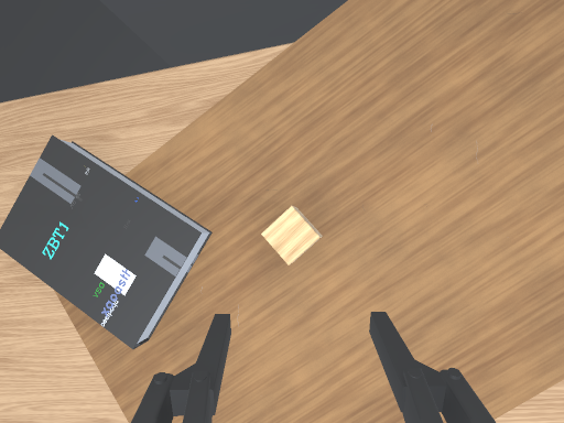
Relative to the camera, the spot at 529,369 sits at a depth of 27.8 cm.
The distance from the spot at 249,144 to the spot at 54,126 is 21.5 cm.
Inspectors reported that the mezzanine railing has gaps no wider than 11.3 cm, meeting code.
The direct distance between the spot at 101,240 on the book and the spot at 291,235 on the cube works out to 17.9 cm.
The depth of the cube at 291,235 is 28.1 cm.
